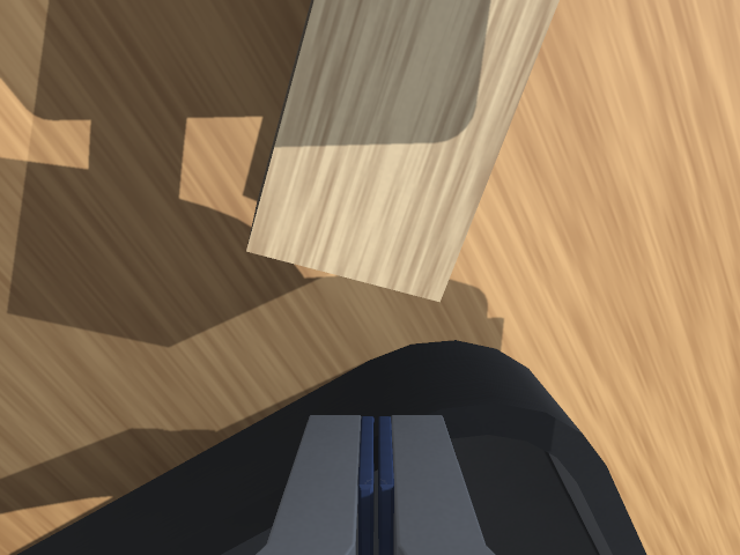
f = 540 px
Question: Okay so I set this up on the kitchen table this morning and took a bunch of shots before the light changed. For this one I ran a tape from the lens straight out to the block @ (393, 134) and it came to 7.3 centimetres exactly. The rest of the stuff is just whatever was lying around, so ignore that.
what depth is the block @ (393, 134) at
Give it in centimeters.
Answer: 7.3 centimetres

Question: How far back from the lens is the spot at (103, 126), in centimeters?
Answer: 9.6 centimetres

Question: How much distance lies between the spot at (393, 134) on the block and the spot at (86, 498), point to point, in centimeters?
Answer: 10.9 centimetres

